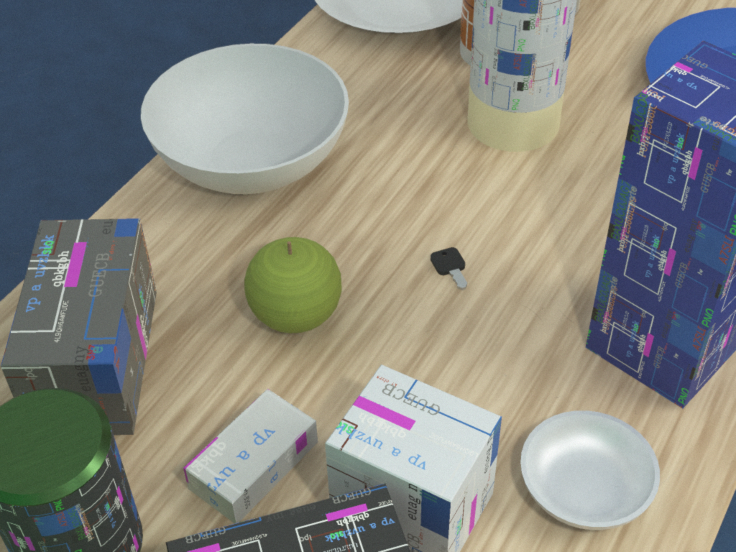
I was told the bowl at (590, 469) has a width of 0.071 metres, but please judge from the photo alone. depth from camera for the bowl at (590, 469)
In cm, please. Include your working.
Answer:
True span: about 8.2 cm
Edges: (522, 470), (659, 470)
Apparent span = 659 - 522 = 137 px
Focal length: about 1120 px
Depth = focal length * true span / apparent span = 1120 * 8.2 / 137 = 67.0 cm
